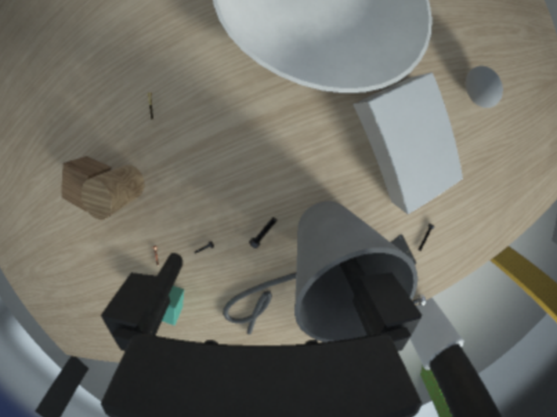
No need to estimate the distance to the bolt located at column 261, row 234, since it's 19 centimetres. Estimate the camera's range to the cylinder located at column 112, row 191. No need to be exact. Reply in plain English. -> The distance between the lens and the cylinder located at column 112, row 191 is 13 centimetres.
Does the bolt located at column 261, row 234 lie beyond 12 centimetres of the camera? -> yes
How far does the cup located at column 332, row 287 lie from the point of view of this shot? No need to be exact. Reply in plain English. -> The cup located at column 332, row 287 has a depth from the camera of 16 centimetres.
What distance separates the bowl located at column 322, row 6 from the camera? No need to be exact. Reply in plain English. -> Seen from the camera, the bowl located at column 322, row 6 lies at a depth of 13 centimetres.
